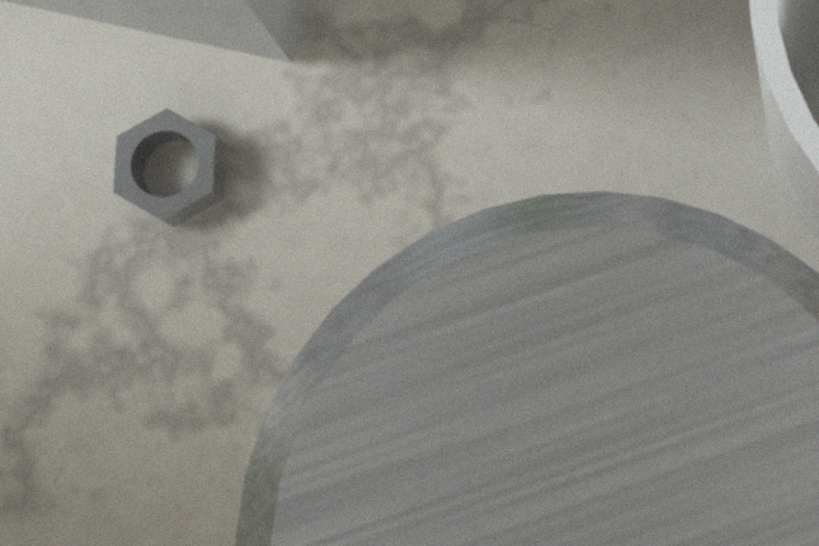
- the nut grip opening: 20mm
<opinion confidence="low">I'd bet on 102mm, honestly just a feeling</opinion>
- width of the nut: 20mm
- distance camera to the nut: 278mm
